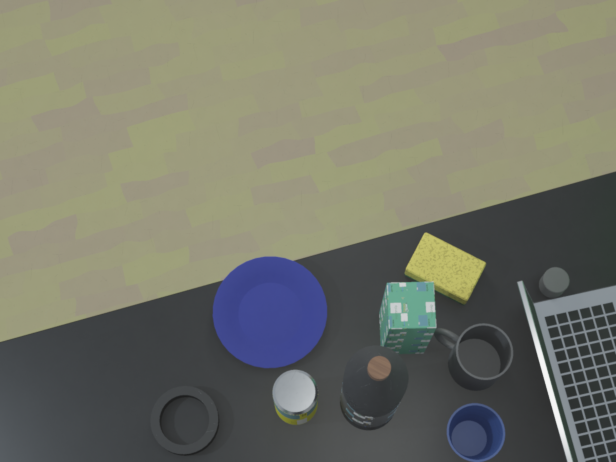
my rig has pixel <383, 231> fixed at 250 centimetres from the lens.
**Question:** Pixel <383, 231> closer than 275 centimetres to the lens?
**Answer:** yes

